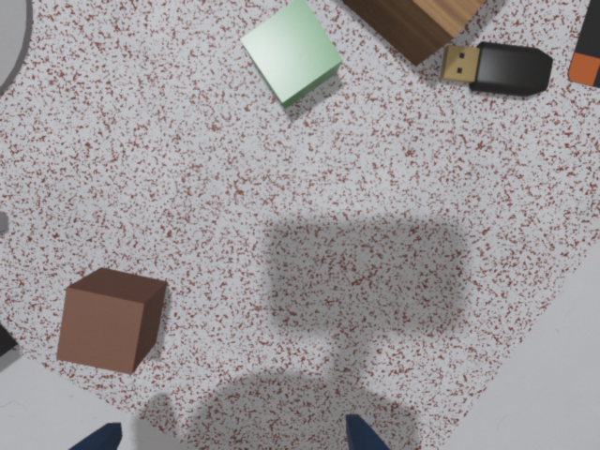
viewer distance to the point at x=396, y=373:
0.191 m
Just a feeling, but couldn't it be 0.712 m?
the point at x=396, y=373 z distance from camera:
0.191 m
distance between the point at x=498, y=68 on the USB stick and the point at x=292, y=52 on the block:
0.077 m
